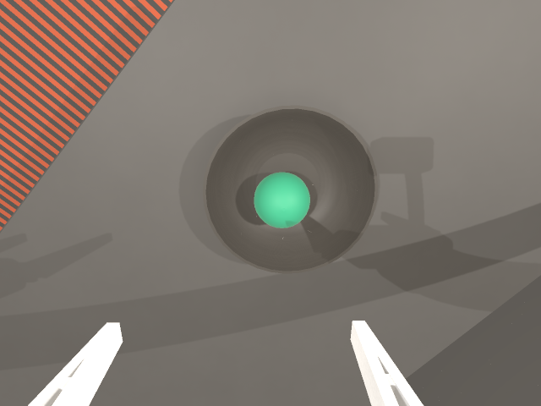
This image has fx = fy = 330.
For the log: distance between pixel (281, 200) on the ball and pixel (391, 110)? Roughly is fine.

6 inches

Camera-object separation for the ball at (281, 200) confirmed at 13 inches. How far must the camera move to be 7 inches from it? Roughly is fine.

6 inches

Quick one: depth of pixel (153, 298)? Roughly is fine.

17 inches

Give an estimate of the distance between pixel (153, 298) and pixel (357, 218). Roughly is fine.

11 inches

